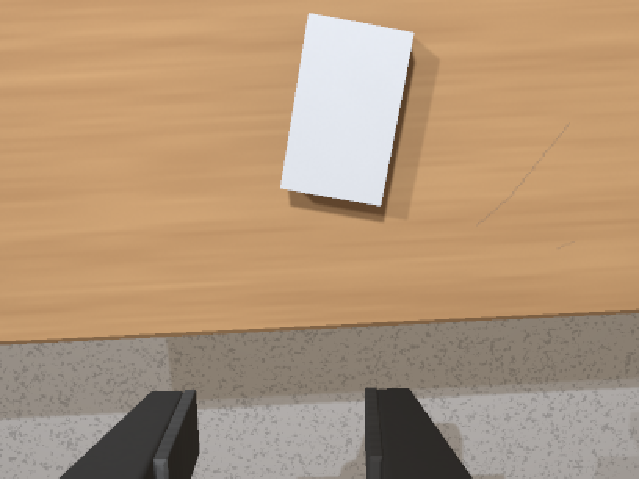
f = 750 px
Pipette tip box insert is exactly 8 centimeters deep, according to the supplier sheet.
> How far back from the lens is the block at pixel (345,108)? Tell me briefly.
I'd estimate 19.2 centimeters.
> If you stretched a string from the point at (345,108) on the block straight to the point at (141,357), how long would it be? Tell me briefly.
The distance is about 112.9 centimeters.
